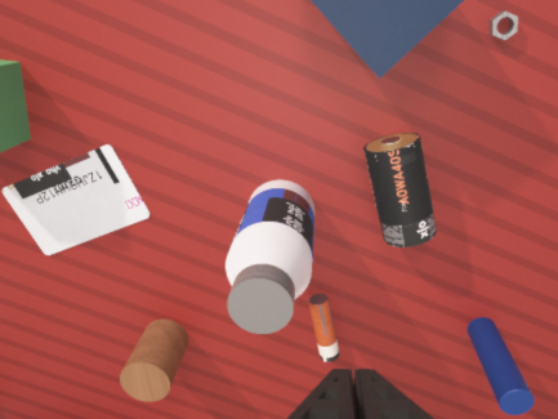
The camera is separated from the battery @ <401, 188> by 10 in.
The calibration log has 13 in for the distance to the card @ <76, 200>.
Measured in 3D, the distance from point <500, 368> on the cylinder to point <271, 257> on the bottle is 7 in.
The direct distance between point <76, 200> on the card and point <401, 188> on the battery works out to 9 in.
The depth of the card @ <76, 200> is 13 in.
